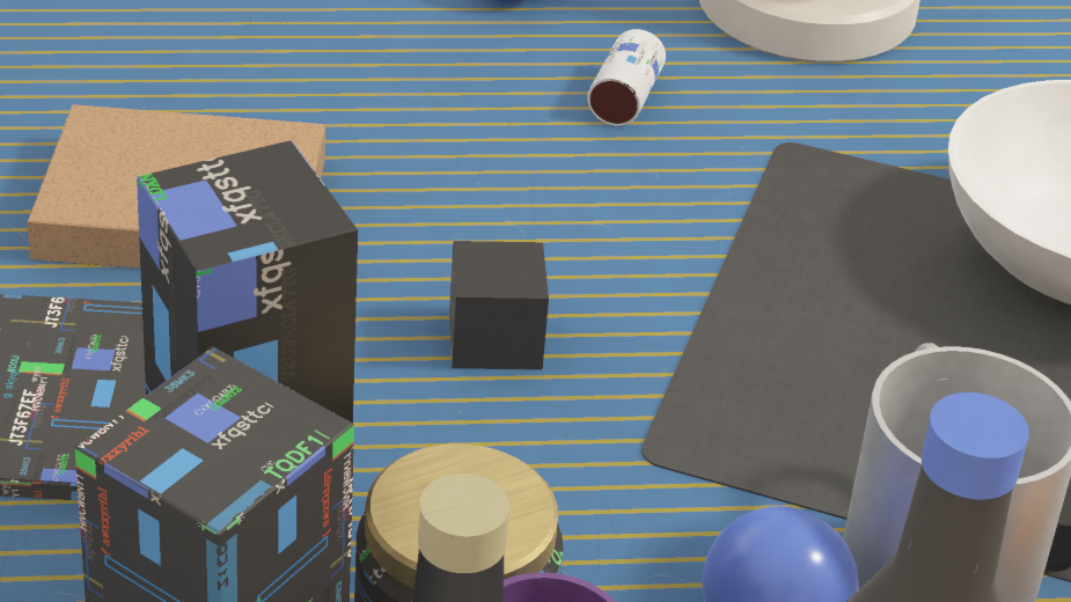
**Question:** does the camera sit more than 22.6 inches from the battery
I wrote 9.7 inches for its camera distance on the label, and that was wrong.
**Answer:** Yes

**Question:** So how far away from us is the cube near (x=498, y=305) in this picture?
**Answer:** In camera coordinates, the cube near (x=498, y=305) has a depth of 44.6 inches.

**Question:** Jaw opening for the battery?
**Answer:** Width-wise, the battery comes in at 1.3 inches.

